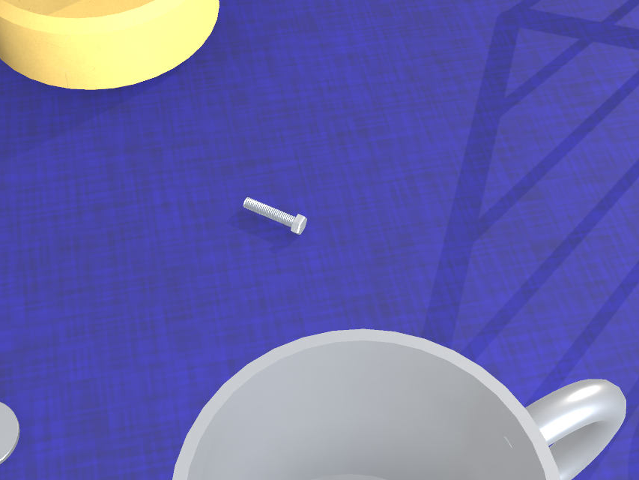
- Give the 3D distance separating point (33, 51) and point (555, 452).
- 23 centimetres
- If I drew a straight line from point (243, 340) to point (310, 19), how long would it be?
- 15.2 centimetres
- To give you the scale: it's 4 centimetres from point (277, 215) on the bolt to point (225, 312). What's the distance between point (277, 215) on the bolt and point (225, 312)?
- 4 centimetres
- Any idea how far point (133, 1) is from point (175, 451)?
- 16.3 centimetres
